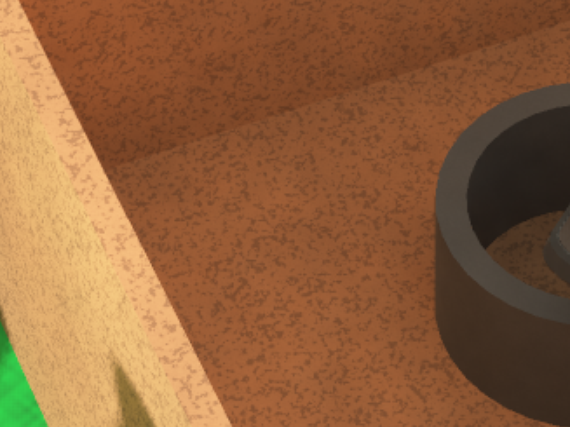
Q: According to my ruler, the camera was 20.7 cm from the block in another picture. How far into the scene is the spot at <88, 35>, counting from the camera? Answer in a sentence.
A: Relative to the camera, the spot at <88, 35> sits at a depth of 98.5 cm.
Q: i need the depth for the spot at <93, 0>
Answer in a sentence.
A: Seen from the camera, the spot at <93, 0> lies at a depth of 97.5 cm.
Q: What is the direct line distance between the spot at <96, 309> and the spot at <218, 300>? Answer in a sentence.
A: In the real scene, the spot at <96, 309> and the spot at <218, 300> are separated by 16.9 cm, point to point.
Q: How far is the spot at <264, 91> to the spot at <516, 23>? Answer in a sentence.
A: Going straight from the spot at <264, 91> to the spot at <516, 23> covers 8.8 cm.
